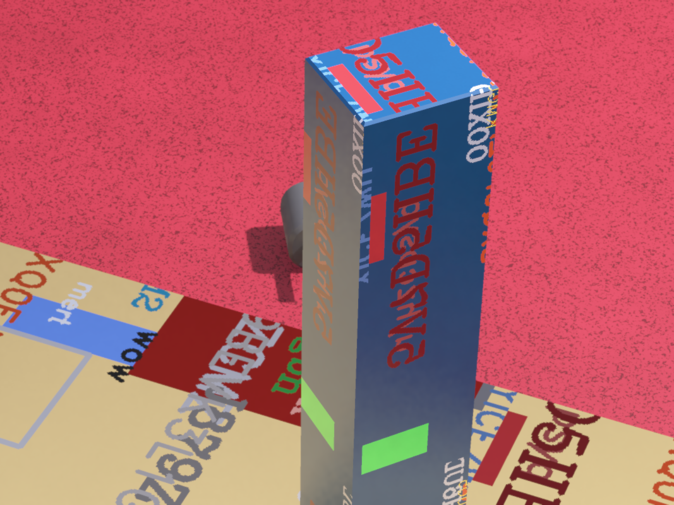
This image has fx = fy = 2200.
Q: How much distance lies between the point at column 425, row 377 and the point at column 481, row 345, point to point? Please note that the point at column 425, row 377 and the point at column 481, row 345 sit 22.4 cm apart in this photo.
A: 22.4 cm
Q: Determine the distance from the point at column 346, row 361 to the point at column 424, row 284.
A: 4.7 cm
